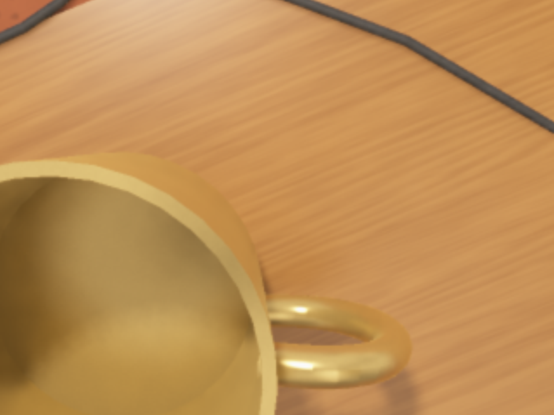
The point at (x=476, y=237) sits 261 mm from the camera.
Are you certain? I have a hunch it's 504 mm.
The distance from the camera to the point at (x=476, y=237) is 261 mm.
